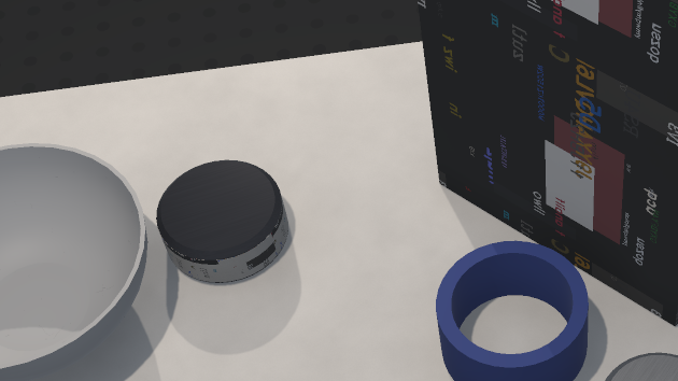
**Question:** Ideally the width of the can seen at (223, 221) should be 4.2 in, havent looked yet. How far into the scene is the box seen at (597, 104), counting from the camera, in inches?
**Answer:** I'd say 31 in.

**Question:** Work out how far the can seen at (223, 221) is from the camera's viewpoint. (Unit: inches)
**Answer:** Estimated at 36.4 in.

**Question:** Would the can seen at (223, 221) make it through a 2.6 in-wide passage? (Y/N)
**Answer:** N

